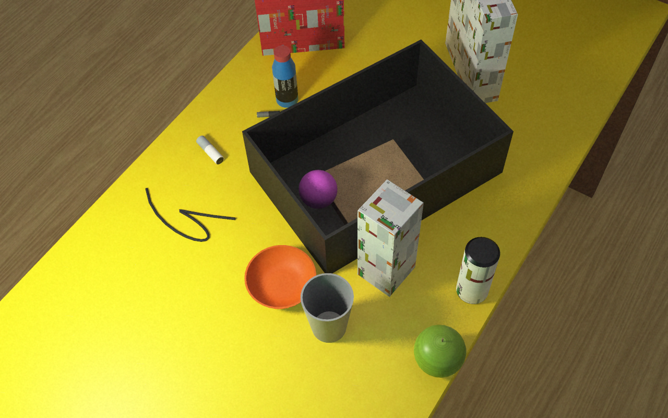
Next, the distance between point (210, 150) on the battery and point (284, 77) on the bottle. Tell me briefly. Straight line: 19.2 centimeters.
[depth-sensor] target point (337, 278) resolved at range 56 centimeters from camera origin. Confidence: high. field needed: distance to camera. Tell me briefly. You said it's 56 centimeters.
